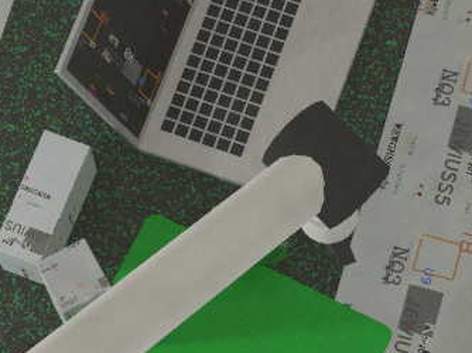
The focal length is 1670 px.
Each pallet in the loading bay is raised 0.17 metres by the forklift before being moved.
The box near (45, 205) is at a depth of 2.05 metres.
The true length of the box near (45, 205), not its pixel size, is 0.18 metres.
